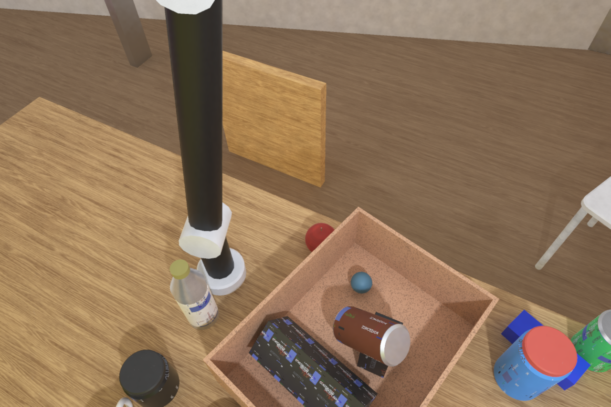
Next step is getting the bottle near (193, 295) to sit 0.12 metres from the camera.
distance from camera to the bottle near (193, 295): 0.74 metres
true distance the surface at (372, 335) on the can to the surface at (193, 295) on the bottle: 0.3 metres
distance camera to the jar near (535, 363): 0.65 metres
